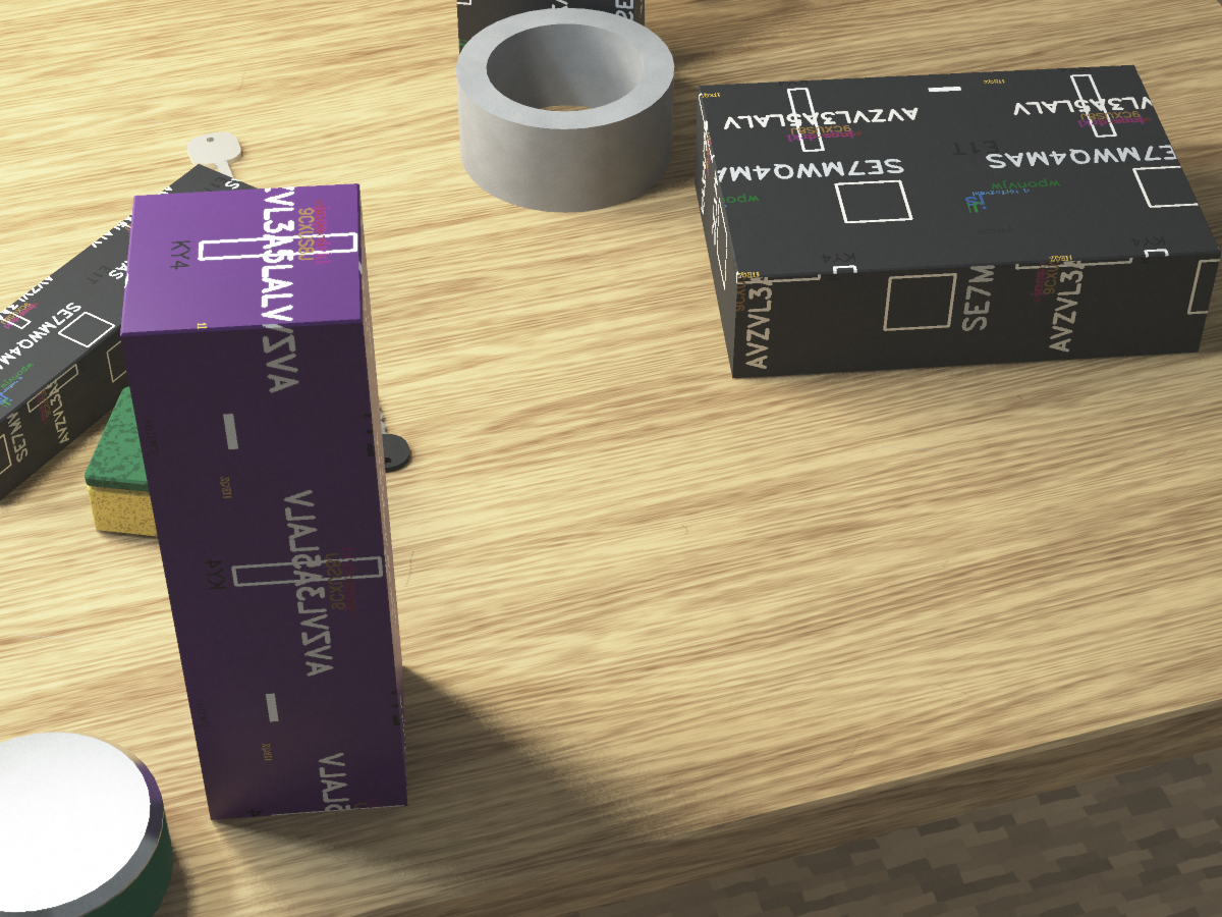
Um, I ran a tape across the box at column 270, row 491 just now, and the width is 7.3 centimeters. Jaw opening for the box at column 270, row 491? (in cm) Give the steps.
Actual size = 7.3 cm (from the question)
So the width is 7.3 cm.
